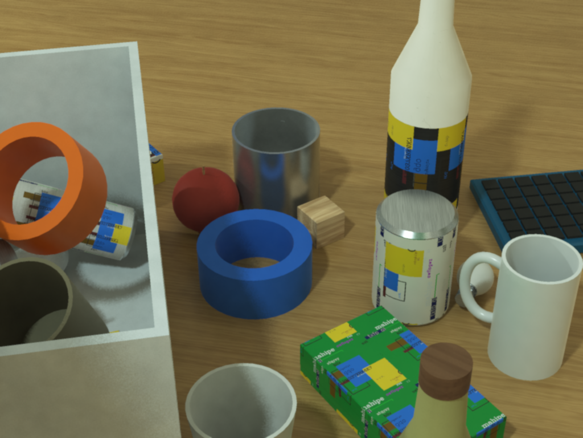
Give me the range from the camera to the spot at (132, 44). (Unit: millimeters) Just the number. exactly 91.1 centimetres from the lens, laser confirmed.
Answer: 911
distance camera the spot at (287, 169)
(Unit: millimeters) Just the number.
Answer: 998
